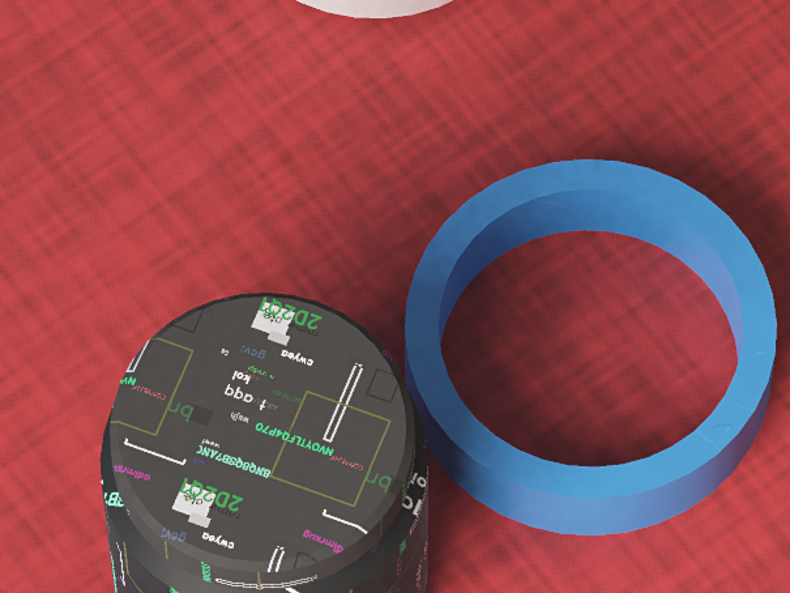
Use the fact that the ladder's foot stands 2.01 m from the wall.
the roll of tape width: 0.09 m
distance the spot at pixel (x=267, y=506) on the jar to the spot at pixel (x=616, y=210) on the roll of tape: 0.17 m
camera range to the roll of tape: 1.57 m
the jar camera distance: 1.45 m
